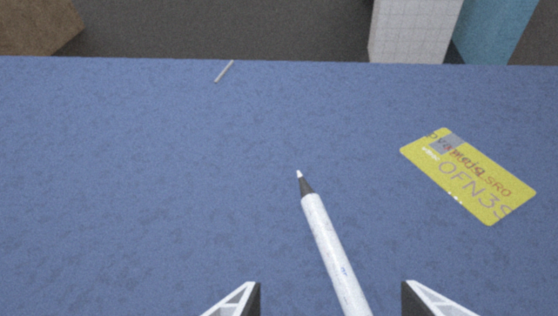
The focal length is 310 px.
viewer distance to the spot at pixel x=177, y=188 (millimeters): 238
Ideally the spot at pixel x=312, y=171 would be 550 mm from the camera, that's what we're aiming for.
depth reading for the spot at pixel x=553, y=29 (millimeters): 1662
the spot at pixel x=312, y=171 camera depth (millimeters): 240
